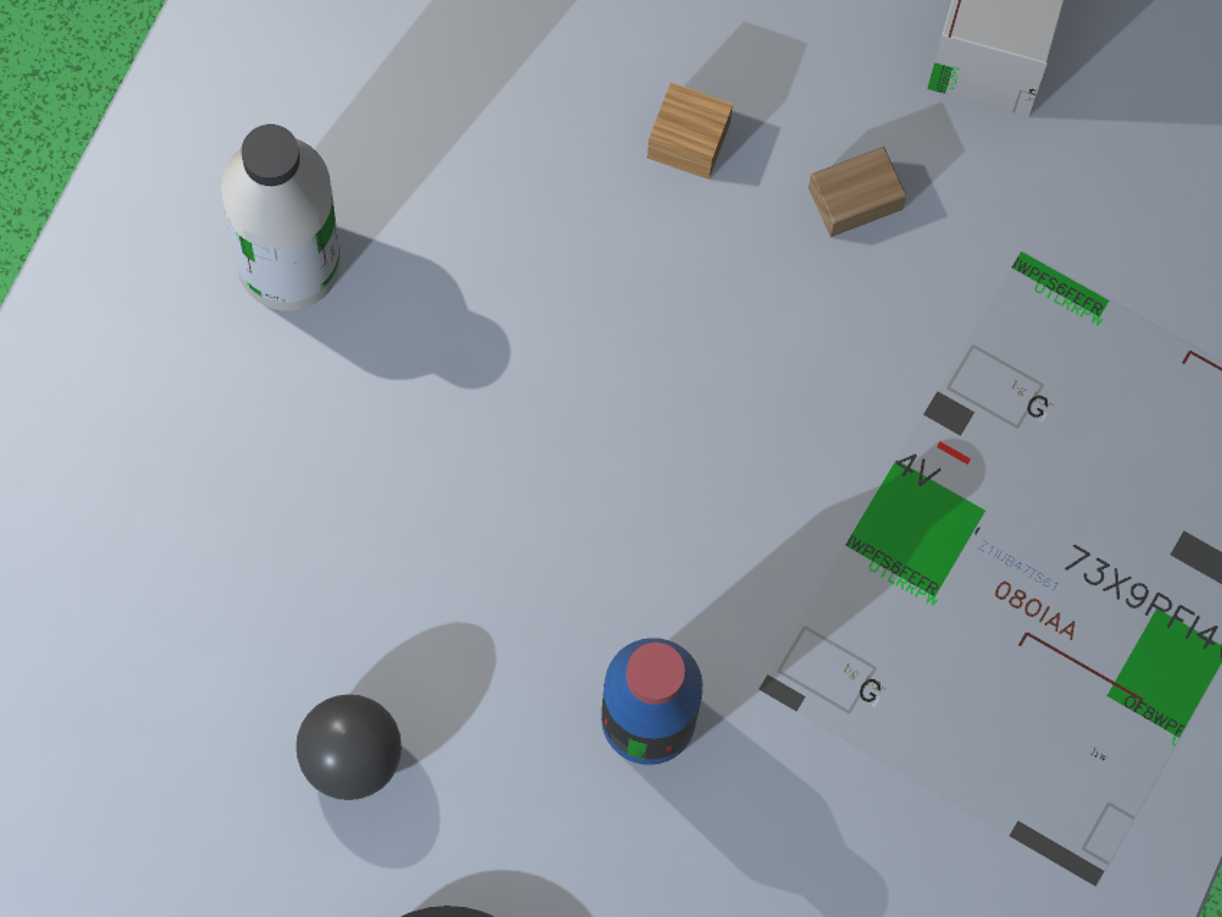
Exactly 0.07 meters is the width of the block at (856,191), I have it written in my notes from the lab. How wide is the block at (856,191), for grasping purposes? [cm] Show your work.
True size ≈ 7.0 cm (from the question)
There's nothing to calculate: the width is 7.0 cm.
